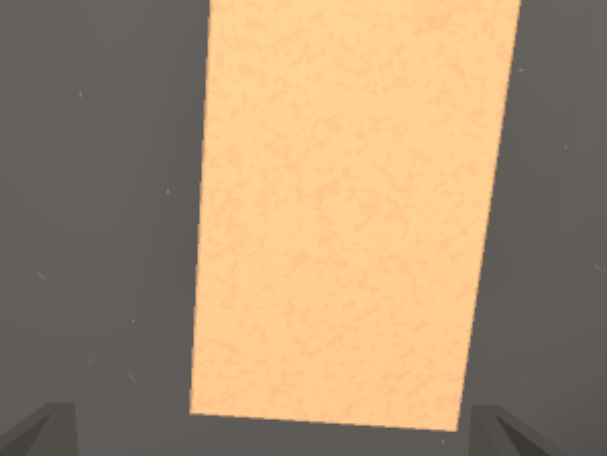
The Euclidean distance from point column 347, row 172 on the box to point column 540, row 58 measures 11 centimetres.
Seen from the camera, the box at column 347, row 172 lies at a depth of 22 centimetres.
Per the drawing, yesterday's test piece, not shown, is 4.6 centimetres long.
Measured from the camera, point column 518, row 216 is 30.6 centimetres away.
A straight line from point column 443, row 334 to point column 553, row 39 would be 12.1 centimetres long.
